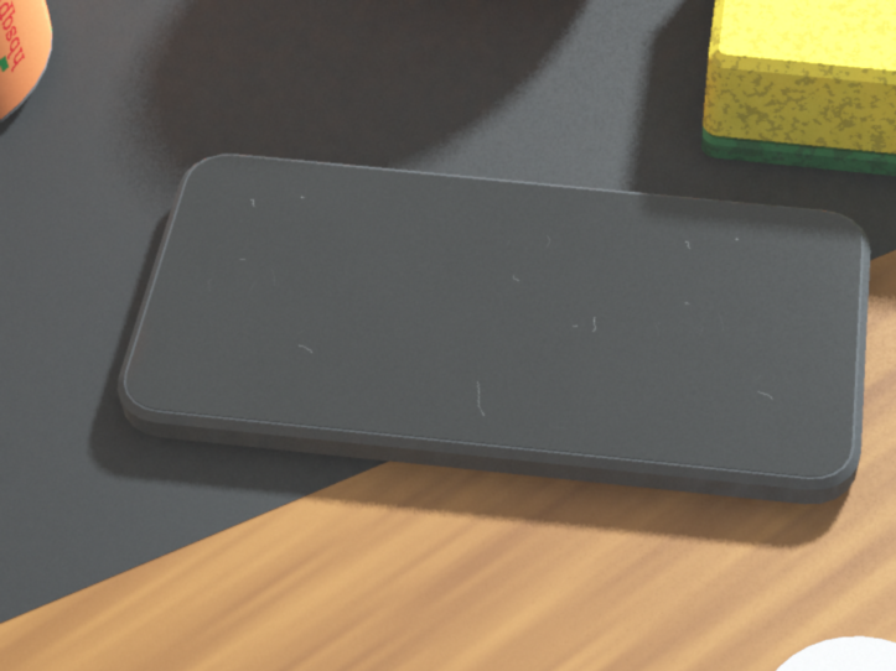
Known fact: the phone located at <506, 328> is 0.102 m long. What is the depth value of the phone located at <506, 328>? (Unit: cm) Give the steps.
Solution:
True size = 10.2 cm (given)
Edges: (147, 290), (864, 362)
Size in the image = √((864 − 147)² + (362 − 290)²) = 721 px
Focal length ≈ 2000 px
Distance = focal length × true size / size in the image = 2000 × 10.2 / 721 = 28.3 cm
